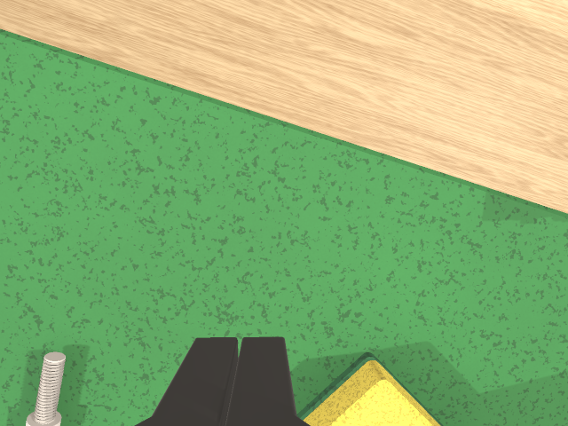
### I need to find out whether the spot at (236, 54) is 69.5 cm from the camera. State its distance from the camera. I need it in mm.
That's 871 mm.

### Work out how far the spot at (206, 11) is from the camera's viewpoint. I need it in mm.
Looks like 855 mm.

